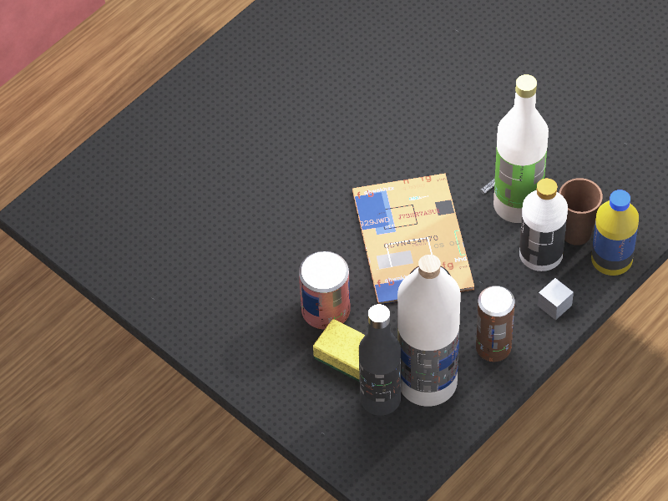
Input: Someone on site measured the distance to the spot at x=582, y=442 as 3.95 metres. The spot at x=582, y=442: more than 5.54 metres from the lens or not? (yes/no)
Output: No.
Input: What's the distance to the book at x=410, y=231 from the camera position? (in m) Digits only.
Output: 3.41
